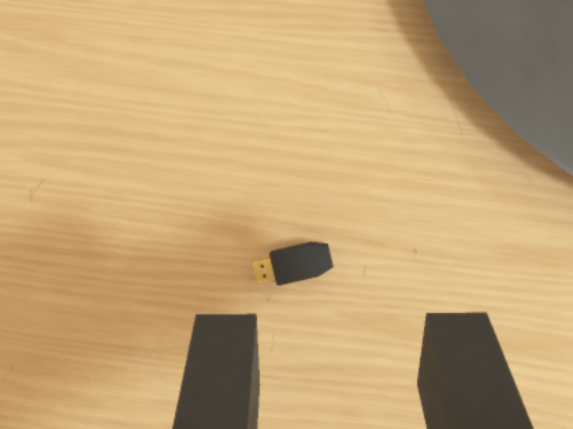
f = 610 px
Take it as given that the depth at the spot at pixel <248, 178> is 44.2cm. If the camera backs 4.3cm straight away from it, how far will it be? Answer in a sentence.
Going by the figure you gave, it's 48.5cm.
